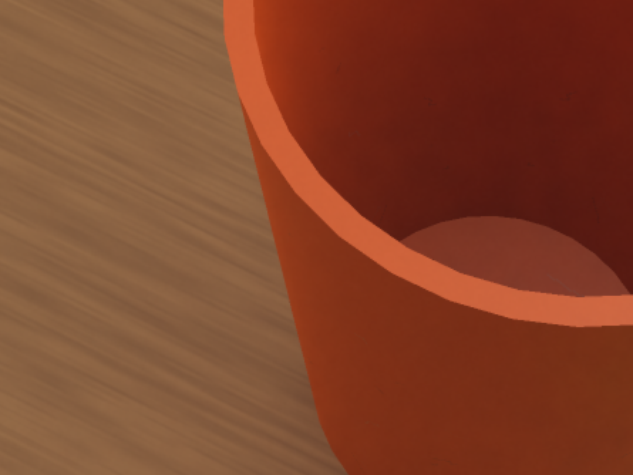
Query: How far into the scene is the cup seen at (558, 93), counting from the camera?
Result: 33cm
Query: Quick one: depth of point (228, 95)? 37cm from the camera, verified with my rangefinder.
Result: 37cm
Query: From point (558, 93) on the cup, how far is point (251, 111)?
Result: 9cm
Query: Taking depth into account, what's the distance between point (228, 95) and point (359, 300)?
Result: 11cm
